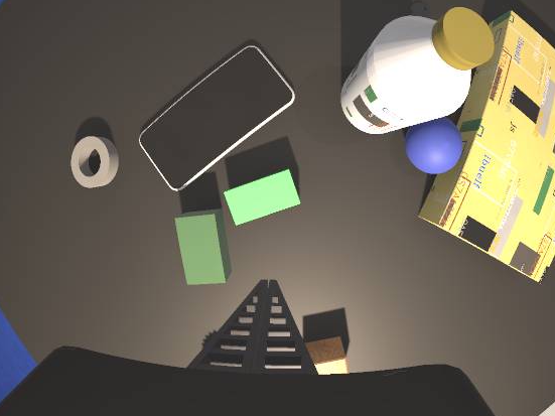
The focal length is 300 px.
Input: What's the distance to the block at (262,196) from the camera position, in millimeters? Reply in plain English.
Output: The camera is separated from the block at (262,196) by 272 millimetres.
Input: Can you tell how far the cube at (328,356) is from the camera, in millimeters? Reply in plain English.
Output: Relative to the camera, the cube at (328,356) sits at a depth of 286 millimetres.
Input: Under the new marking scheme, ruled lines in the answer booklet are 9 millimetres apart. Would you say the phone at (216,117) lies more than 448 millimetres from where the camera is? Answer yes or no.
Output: No.
